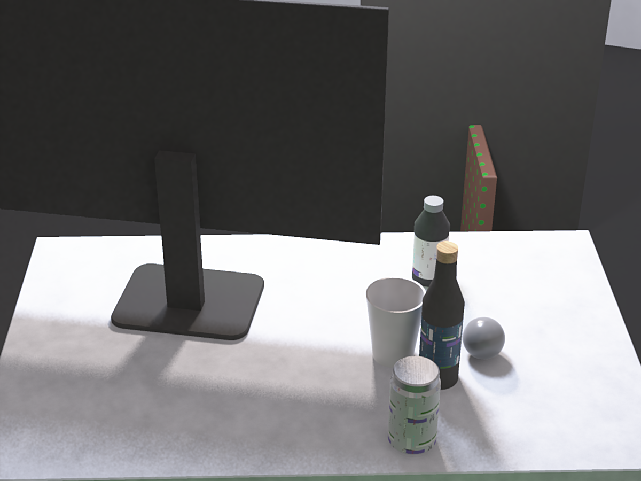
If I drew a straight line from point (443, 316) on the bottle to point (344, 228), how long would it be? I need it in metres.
roughly 0.2 m
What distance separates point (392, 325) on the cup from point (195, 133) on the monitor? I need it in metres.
It comes to 0.4 m.
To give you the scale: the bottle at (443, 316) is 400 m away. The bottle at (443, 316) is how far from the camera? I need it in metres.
It looks closer to 1.7 m, so I'd double-check that 400 m.
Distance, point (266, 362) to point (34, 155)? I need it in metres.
About 0.5 m.
